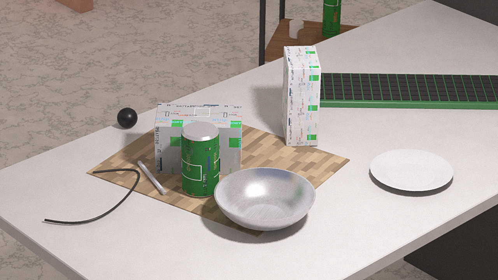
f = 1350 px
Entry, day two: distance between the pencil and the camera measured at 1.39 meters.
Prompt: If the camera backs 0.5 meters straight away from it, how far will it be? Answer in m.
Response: 1.89 meters.

